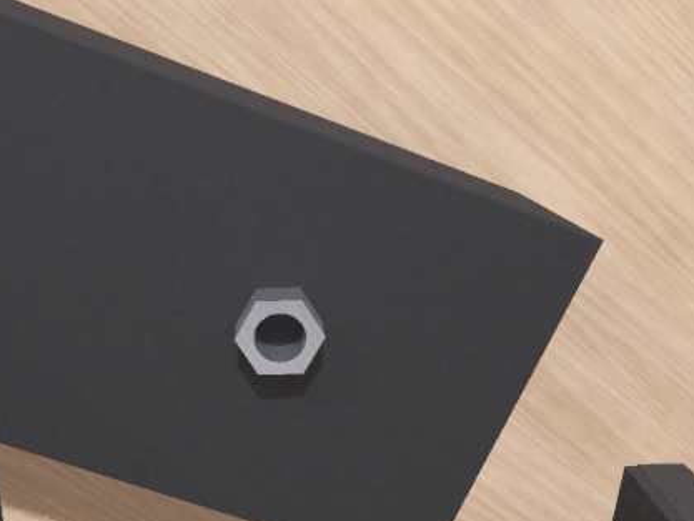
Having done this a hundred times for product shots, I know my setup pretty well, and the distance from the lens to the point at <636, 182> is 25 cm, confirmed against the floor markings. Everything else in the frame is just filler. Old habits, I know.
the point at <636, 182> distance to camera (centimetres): 25
